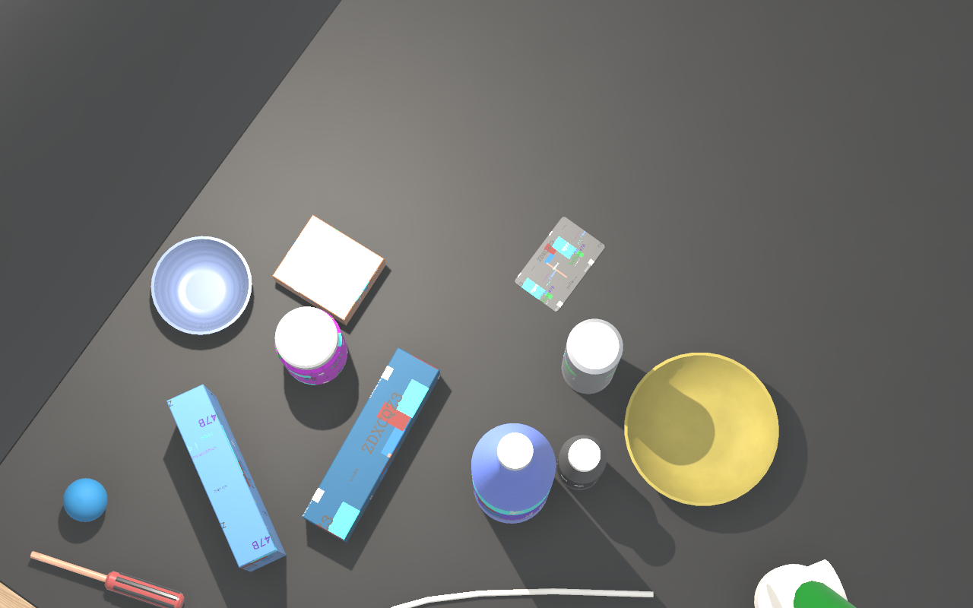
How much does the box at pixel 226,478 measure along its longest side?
18 cm

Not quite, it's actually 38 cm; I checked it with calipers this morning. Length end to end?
38 cm

